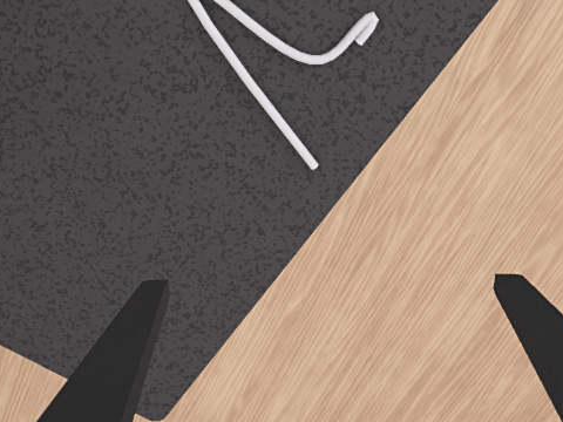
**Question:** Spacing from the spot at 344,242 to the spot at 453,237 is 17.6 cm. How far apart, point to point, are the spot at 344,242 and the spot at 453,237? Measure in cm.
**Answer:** 17.6 cm

